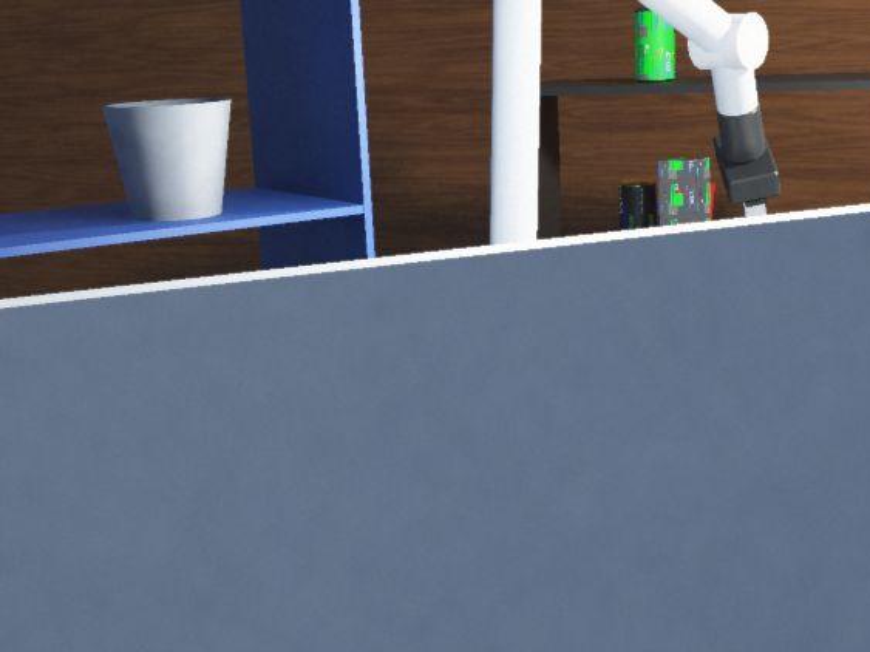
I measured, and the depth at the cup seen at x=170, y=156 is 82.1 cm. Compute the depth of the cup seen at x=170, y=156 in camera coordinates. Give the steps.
Depth = 82.1 cm (as stated)
There's nothing to calculate: the depth is 82.1 cm.
